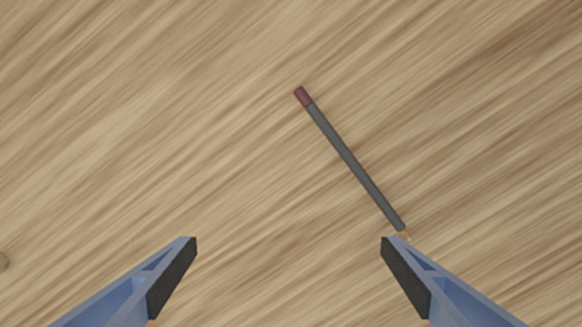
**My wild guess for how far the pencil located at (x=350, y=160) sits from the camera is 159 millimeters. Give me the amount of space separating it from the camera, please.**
~182 millimeters

